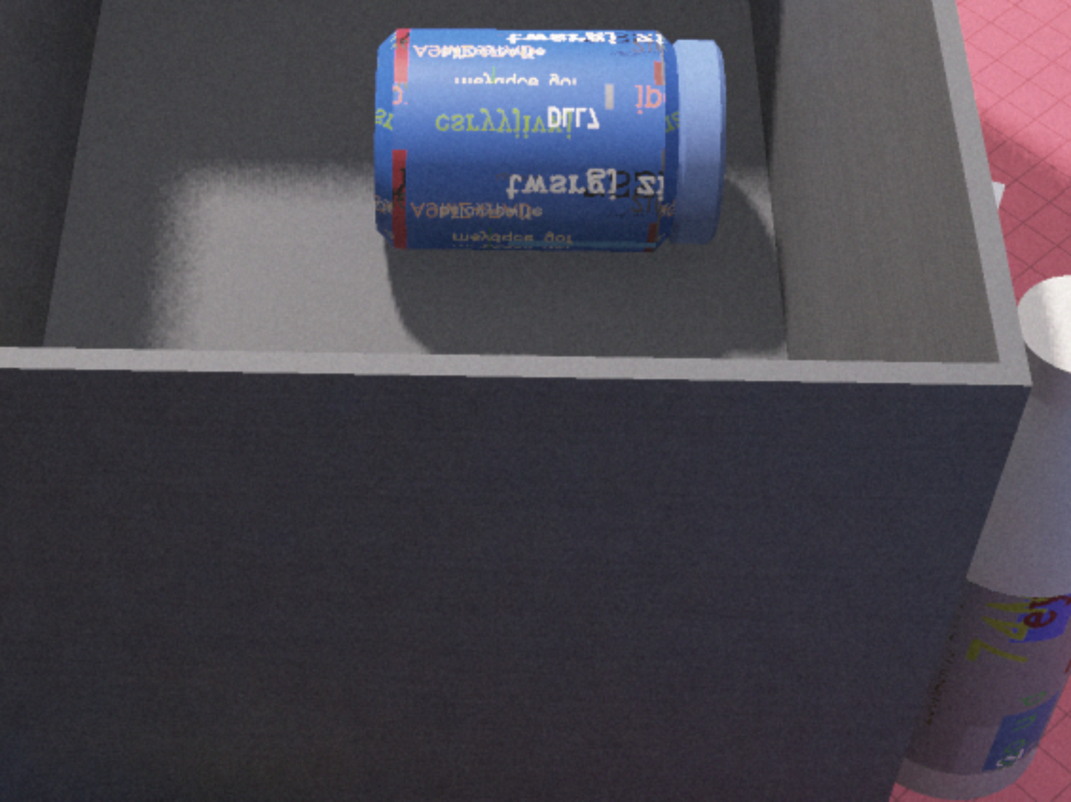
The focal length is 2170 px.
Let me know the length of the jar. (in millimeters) Around 112 mm, longest side.
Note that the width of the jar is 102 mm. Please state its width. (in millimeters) 102 mm wide.
